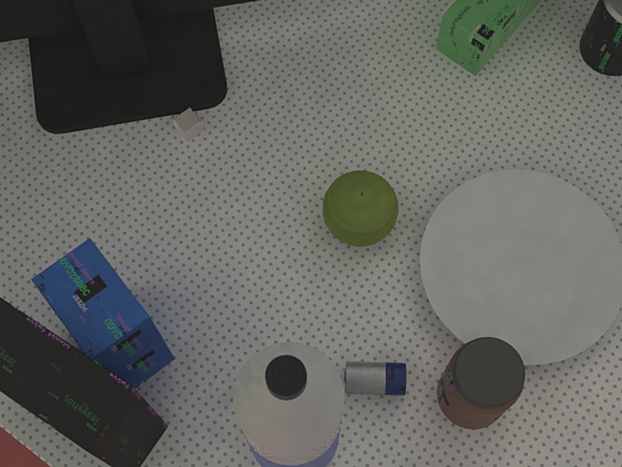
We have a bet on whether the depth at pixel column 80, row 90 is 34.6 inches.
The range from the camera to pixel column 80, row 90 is 43.7 inches.
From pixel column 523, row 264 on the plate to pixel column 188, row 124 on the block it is 15.7 inches.
